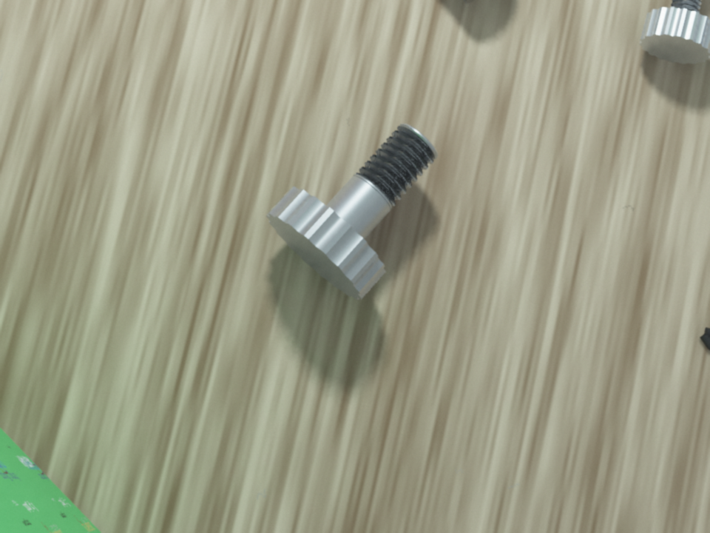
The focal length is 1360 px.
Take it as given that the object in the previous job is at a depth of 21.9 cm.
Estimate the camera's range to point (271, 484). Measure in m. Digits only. 0.523
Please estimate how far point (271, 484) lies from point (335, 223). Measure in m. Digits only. 0.106
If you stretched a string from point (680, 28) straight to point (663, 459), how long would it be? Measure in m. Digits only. 0.169
